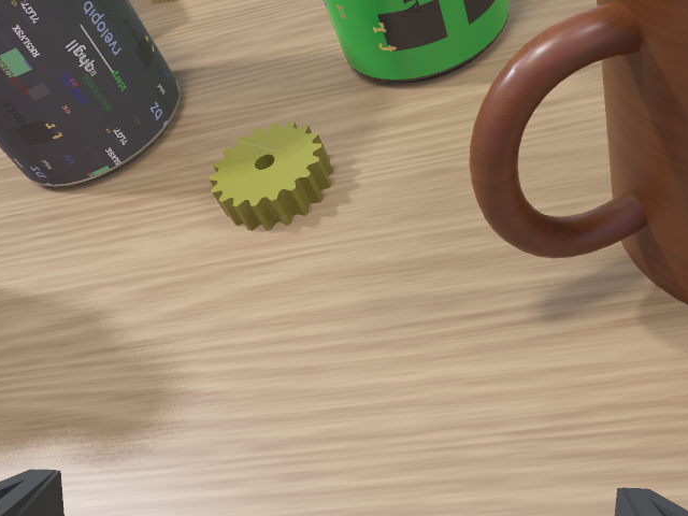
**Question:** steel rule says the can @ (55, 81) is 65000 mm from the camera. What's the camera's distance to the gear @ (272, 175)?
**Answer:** 244 mm.

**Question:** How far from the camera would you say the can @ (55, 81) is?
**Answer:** Roughly 263 mm. The 65000 mm figure must have the wrong number or unit.

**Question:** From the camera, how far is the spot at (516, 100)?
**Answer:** 137 mm.

